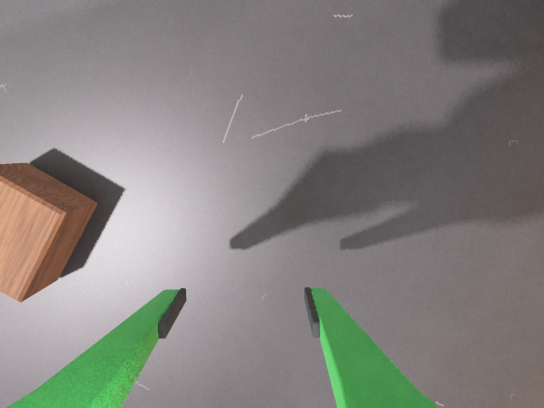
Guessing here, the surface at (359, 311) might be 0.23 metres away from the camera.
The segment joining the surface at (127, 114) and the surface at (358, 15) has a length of 0.12 metres.
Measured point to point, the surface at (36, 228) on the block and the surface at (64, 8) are 0.1 metres apart.
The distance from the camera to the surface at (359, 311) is 0.18 metres.
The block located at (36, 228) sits 0.15 metres from the camera.
